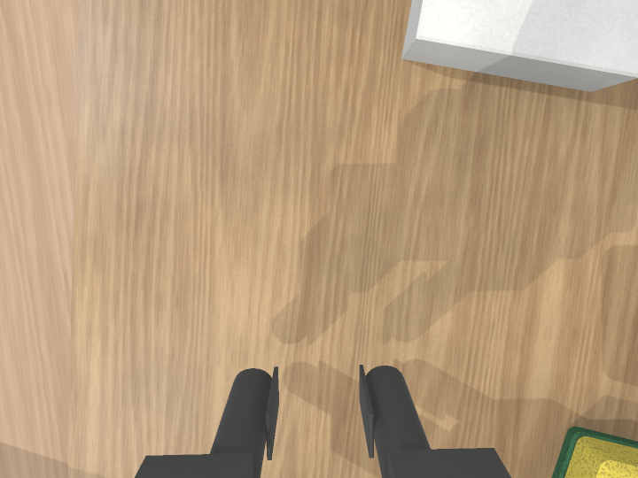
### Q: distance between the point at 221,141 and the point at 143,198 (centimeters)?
Approx. 3.3 centimeters.

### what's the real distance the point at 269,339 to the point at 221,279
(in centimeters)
Approx. 2.7 centimeters.

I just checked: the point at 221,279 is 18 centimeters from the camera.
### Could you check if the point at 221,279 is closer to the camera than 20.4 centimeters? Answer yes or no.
Yes.

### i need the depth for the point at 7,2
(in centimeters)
Approx. 17 centimeters.

